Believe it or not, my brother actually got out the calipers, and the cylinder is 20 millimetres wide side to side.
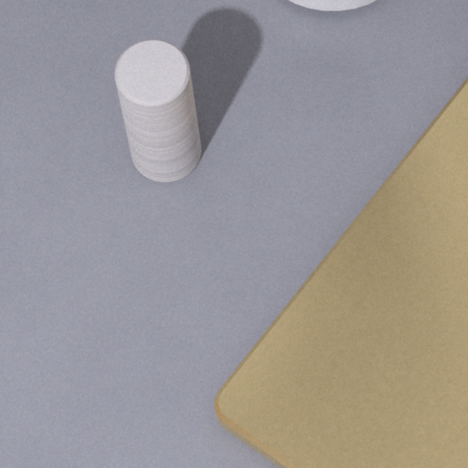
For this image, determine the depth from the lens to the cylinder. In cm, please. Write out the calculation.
Physical size ≈ 2.0 cm (from the question)
Edges: (123, 118), (194, 103)
Apparent size = √((194 - 123)² + (118 - 103)²) = 73 px
Focal length ≈ 2240 px
Distance from the camera = focal length · physical size / apparent size = 2240 · 2.0 / 73 = 61.4 cm
